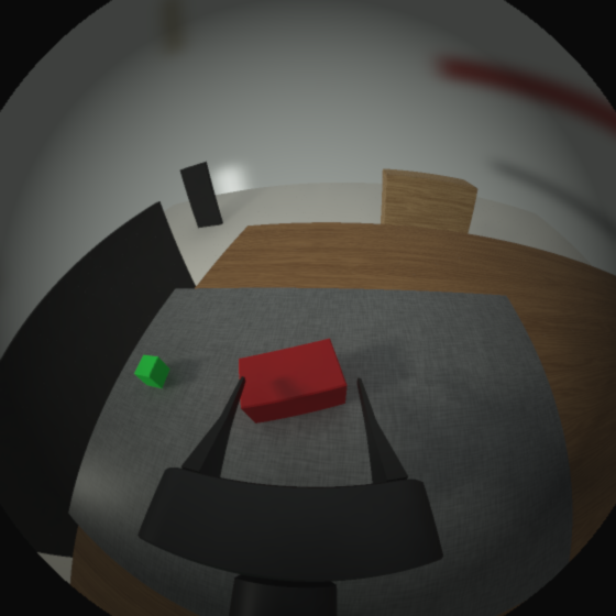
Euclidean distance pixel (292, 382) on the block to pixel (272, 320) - 0.126 m
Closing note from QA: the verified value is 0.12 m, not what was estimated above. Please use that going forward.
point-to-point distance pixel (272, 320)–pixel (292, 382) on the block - 0.12 m
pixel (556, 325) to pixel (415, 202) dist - 1.019 m
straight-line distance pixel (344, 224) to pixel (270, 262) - 0.196 m
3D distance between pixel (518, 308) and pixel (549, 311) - 0.084 m
